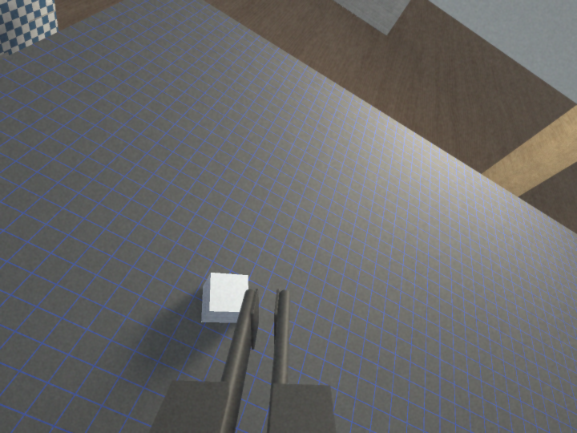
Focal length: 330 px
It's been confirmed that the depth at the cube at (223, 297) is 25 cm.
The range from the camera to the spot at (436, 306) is 37.7 cm.
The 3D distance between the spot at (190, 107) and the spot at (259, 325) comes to 25.9 cm.
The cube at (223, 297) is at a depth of 25 cm.
